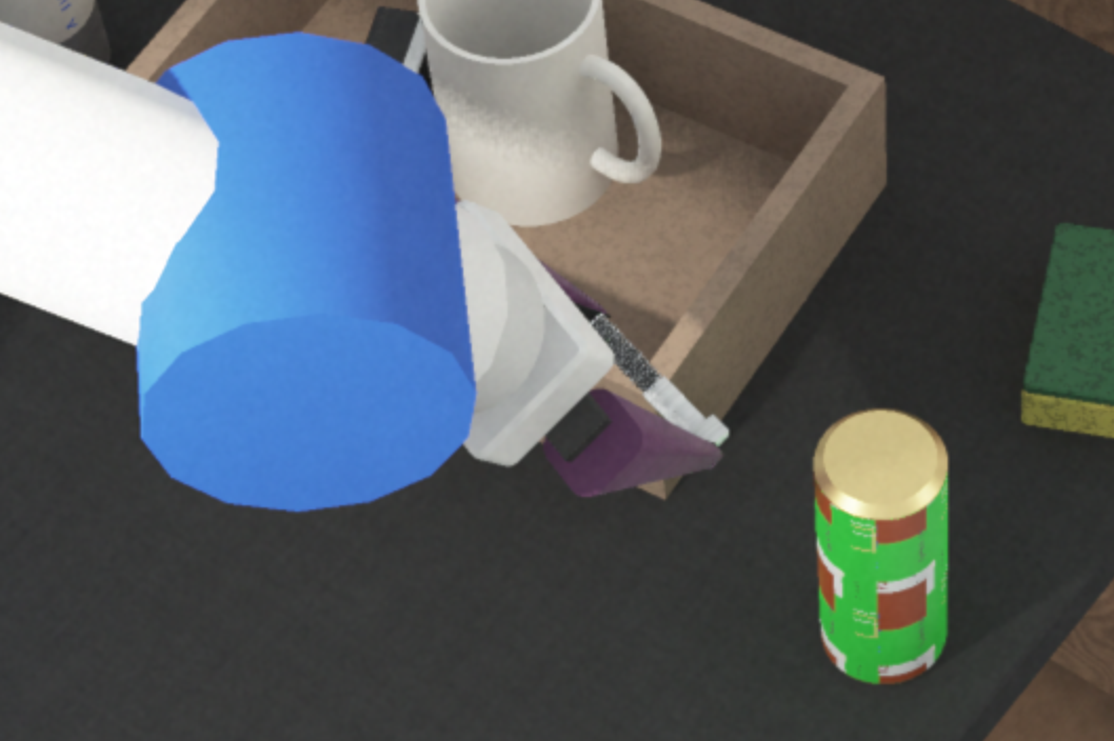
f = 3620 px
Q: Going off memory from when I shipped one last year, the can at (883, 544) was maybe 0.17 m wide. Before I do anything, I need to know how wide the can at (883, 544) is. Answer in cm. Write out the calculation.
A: Depth ≈ 145.1 cm
Opposite edges: (818, 546), (946, 546)
Span in the image = 946 - 818 = 128 px
True span = depth * span in the image / focal length = 145.1 * 128 / 3620 = 5.1 cm
